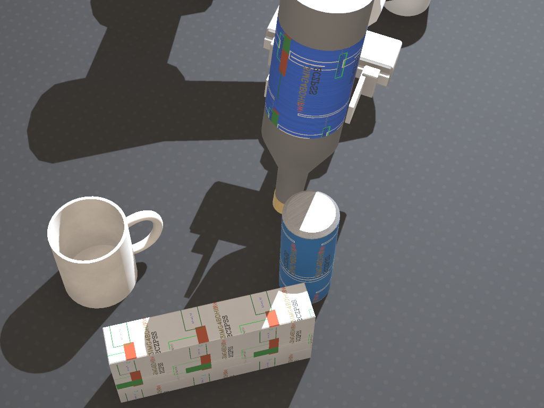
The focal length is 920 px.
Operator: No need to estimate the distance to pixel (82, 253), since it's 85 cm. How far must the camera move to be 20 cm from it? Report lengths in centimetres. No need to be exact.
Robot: 65 cm
